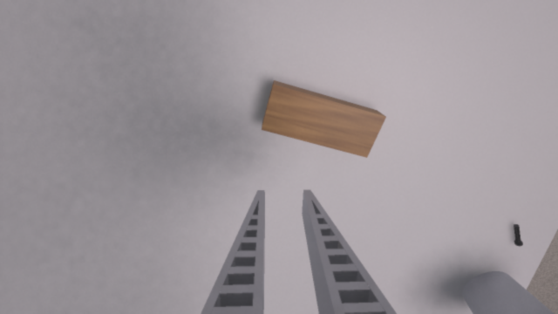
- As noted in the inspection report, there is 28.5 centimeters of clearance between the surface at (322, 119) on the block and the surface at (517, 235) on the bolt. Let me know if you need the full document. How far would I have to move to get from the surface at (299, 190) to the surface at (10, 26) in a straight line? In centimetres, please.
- Approximately 28.9 cm.
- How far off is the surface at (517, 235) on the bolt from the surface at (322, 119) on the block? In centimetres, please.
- 28.5 cm.
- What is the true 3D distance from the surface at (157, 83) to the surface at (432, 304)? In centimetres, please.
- Approximately 44.5 cm.
